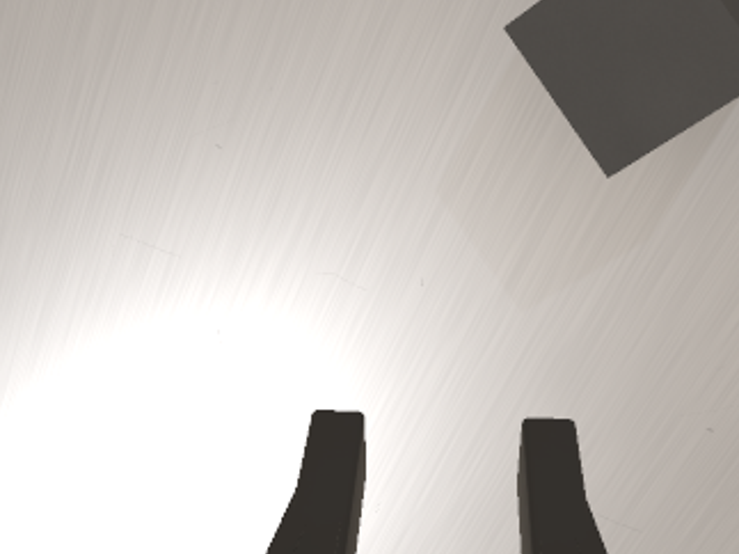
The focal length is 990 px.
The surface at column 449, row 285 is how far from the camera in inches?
11.5 inches

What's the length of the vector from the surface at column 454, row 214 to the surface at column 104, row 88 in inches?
4.7 inches

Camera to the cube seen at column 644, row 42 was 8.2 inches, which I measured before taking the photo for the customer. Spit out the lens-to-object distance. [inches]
8.2 inches

